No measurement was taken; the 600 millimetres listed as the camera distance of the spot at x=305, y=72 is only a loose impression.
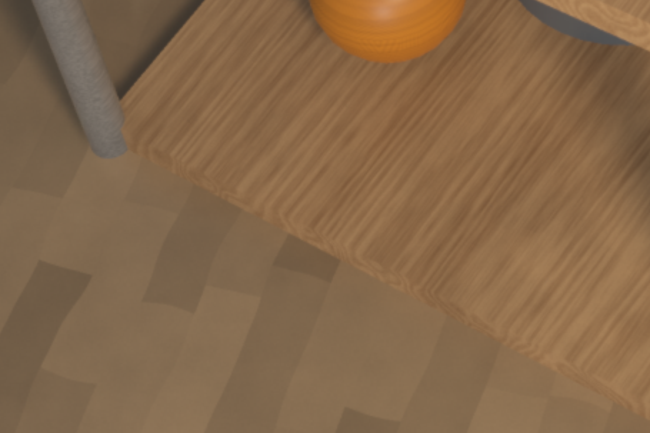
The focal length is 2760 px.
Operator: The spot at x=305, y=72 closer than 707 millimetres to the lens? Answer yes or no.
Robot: No.
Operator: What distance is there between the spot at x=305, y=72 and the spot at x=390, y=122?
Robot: 44 millimetres.
